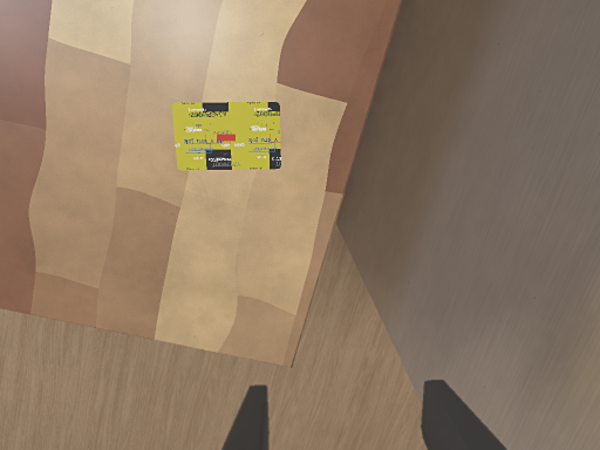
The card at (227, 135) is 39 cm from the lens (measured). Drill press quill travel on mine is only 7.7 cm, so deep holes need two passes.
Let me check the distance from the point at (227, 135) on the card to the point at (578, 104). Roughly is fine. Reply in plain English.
A straight line from the point at (227, 135) on the card to the point at (578, 104) would be 31 cm long.
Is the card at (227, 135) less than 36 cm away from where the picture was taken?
no
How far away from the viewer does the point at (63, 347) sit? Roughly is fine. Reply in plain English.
The distance between the lens and the point at (63, 347) is 135 cm.
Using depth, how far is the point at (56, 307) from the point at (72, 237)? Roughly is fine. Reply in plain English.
The Euclidean distance from the point at (56, 307) to the point at (72, 237) measures 8 cm.
